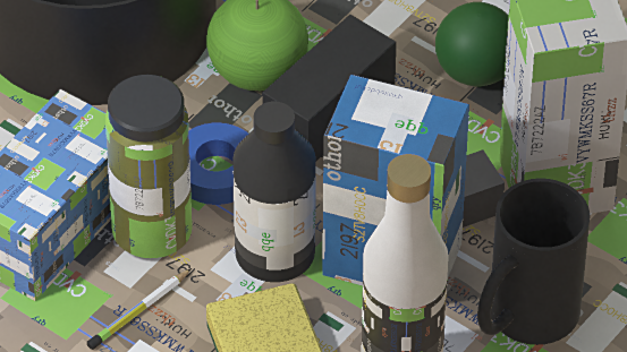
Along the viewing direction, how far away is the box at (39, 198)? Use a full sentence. Measured from the camera, the box at (39, 198) is 2.59 metres away.
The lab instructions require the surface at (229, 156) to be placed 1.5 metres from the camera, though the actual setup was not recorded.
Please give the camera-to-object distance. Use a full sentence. Relative to the camera, the surface at (229, 156) sits at a depth of 2.71 metres.
